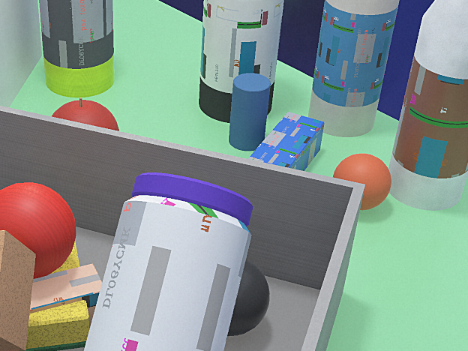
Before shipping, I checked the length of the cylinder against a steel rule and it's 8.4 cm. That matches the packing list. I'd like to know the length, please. 8.4 cm end to end.
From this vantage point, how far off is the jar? 47.2 cm from the camera.
